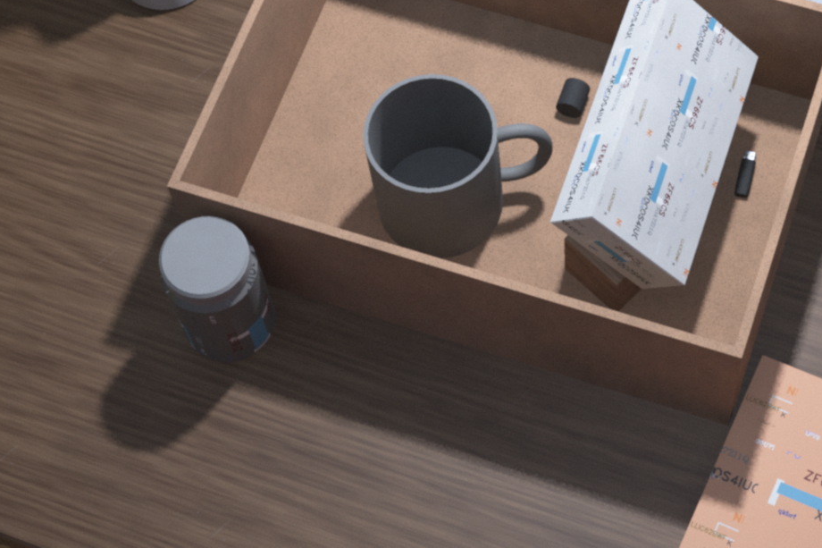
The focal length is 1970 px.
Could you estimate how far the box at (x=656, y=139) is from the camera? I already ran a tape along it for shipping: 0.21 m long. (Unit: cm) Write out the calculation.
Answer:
True span = 21.0 cm (given)
Opposite edges: (612, 267), (704, 10)
Span in the image = sqrt((704 - 612)^2 + (267 - 10)^2) = 273 px
Distance = focal length * true span / span in the image = 1970 * 21.0 / 273 = 151.5 cm
